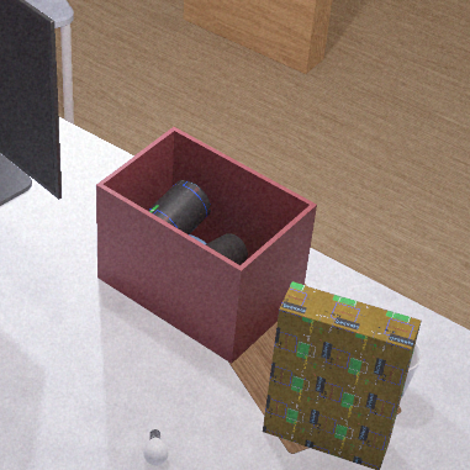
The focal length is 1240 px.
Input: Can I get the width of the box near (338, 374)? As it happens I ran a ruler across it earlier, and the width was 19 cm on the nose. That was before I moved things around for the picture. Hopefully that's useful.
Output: 19 cm
